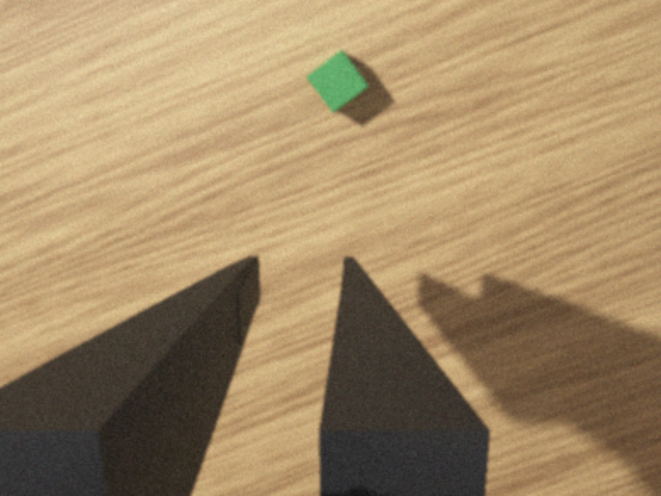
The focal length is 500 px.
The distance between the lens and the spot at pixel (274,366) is 12 inches.
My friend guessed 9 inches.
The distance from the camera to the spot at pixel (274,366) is 12 inches.
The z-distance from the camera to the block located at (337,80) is 9 inches.
